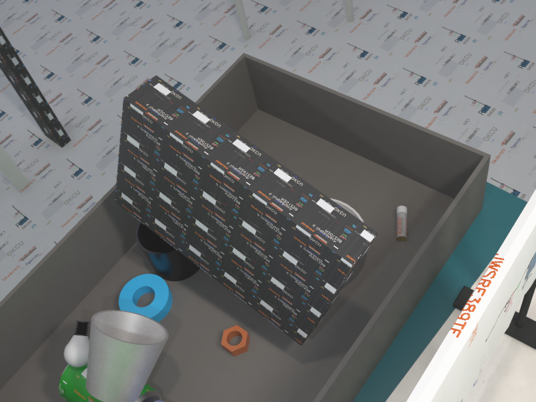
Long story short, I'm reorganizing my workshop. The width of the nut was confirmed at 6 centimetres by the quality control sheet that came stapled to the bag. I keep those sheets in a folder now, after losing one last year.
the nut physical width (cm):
6
